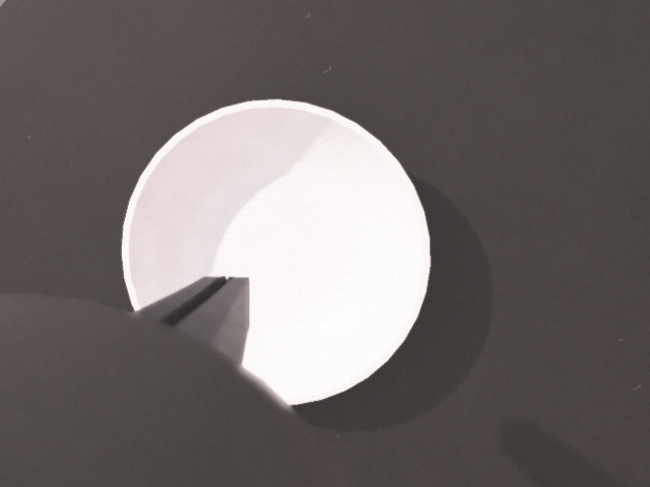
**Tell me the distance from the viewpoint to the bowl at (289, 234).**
270 mm.

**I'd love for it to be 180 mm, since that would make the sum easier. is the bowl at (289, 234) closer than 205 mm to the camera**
No.

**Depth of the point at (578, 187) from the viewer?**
266 mm.

